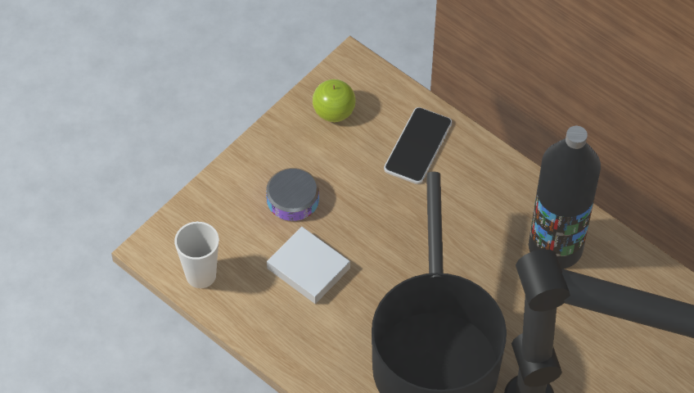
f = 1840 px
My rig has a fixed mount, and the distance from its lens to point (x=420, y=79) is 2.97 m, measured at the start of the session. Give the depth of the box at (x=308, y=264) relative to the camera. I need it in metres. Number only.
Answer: 2.19
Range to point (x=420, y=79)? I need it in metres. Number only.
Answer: 2.97
